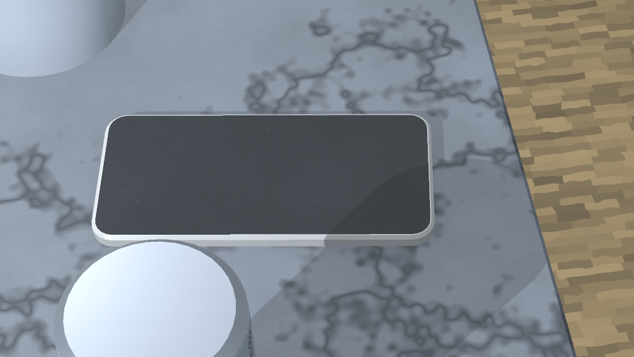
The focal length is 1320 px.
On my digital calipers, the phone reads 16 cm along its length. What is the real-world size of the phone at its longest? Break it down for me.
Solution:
Real size ≈ 16.0 cm (from the question)
So the length is 16.0 cm.
